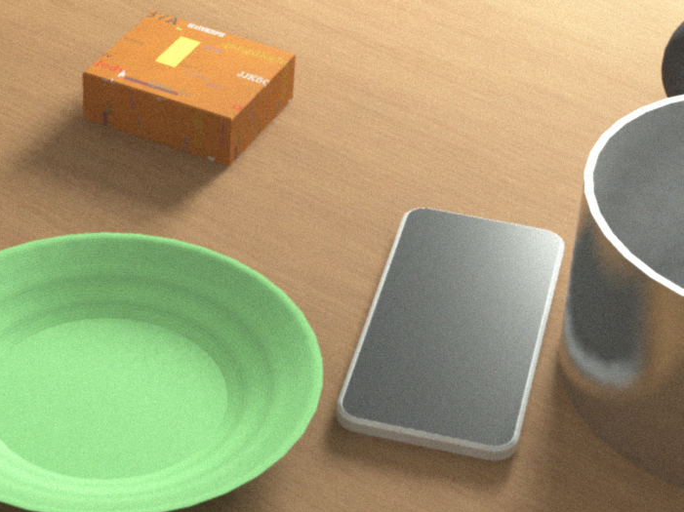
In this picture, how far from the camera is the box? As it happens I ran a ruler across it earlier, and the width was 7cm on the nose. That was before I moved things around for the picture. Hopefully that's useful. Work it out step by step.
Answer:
Actual span = 7.0 cm (from the question)
Edges: (97, 60), (277, 114)
Apparent span = √((277 − 97)² + (114 − 60)²) = 188 px
Focal length ≈ 1920 px
Distance from the camera = focal length × actual span / apparent span = 1920 × 7.0 / 188 = 71.5 cm
